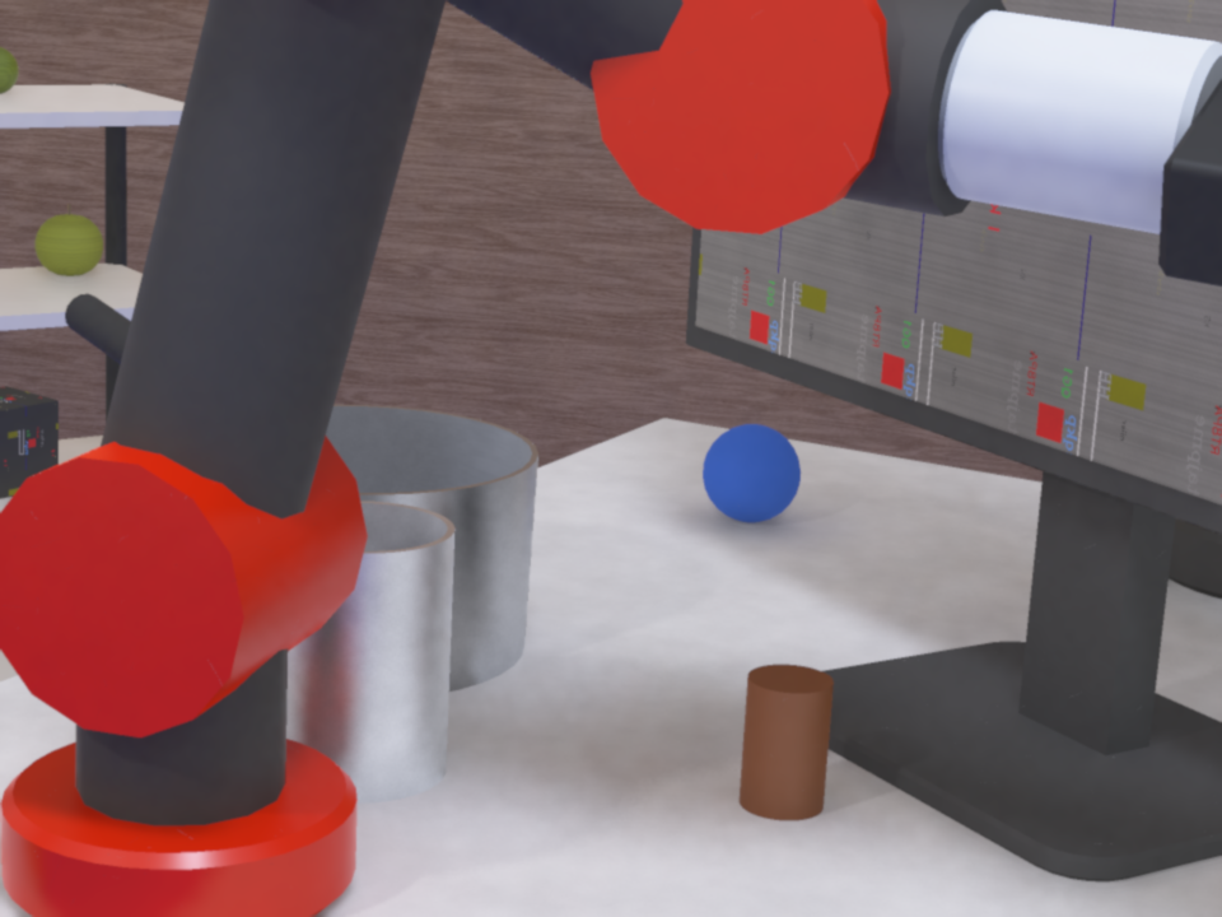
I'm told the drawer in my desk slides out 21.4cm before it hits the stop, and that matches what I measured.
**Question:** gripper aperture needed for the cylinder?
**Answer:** ~3.3cm.

